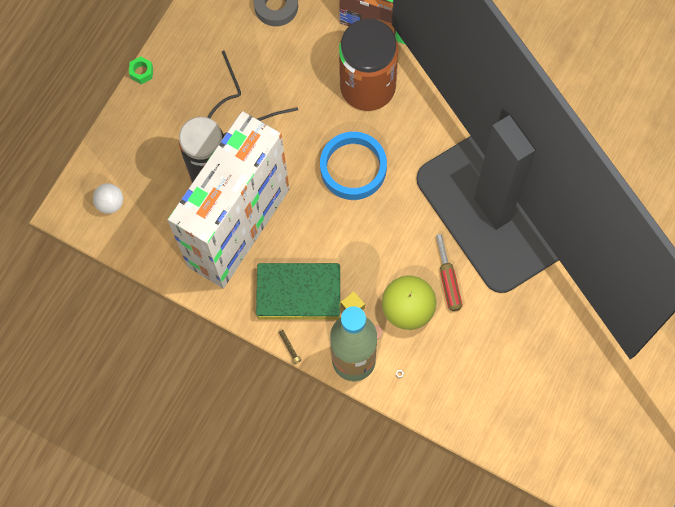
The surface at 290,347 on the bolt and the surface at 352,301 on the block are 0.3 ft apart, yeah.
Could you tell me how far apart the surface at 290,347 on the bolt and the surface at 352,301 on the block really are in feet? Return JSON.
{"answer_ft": 0.3}
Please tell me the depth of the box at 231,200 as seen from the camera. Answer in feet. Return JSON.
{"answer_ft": 4.7}
